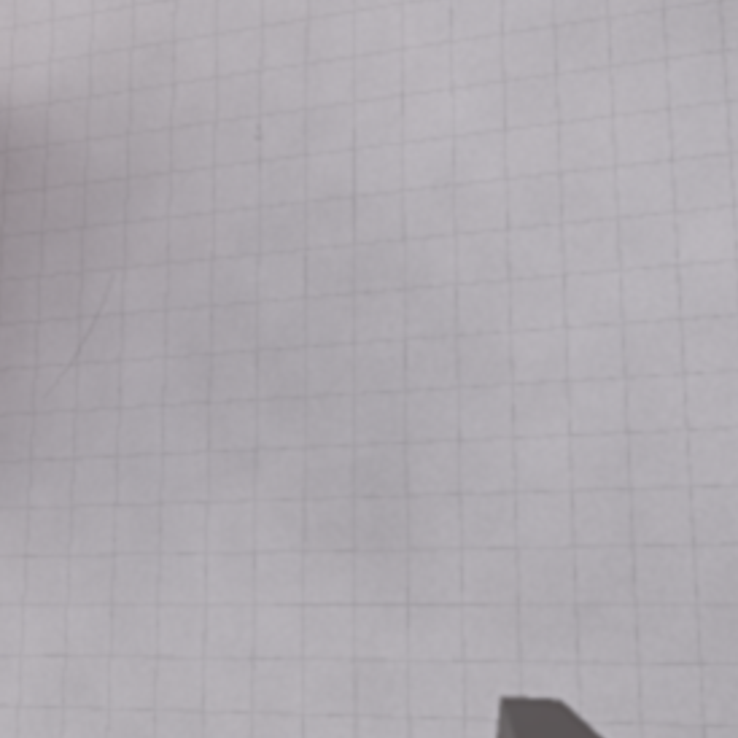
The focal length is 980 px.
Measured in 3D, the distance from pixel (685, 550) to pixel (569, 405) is 3 cm.
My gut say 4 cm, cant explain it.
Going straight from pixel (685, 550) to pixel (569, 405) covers 3 cm.
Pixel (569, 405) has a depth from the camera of 16 cm.
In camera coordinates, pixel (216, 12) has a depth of 20 cm.
